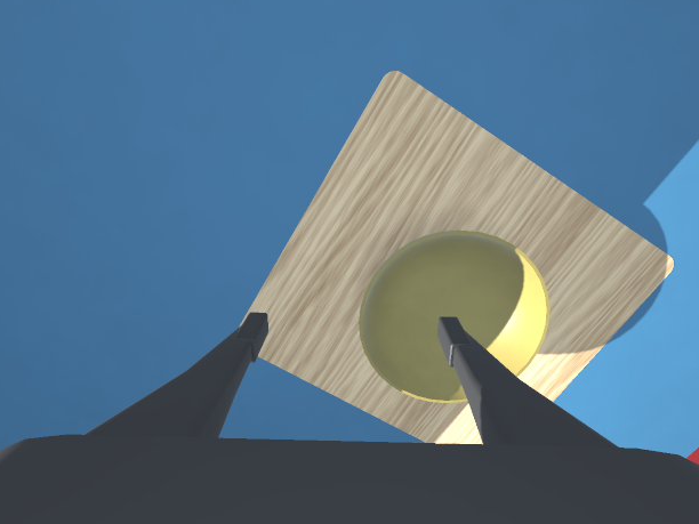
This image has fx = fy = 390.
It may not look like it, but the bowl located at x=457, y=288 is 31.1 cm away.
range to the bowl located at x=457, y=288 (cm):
31.1
